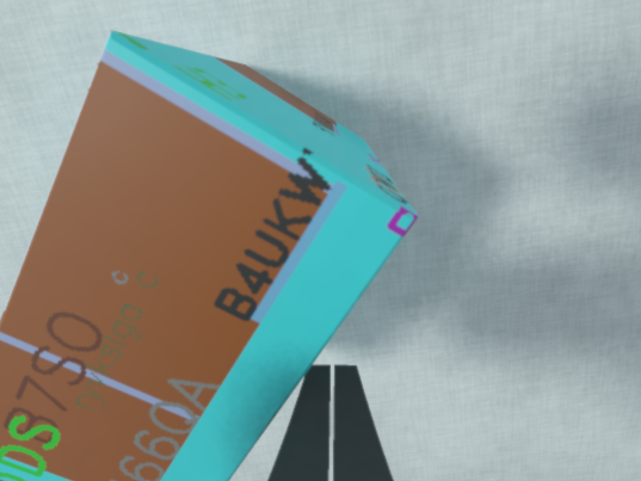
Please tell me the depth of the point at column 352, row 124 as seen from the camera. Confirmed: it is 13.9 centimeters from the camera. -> It's 13.9 centimeters, as stated.
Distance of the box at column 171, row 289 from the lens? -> Depth: 6.2 centimeters.
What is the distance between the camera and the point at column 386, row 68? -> That's 13.2 centimeters.
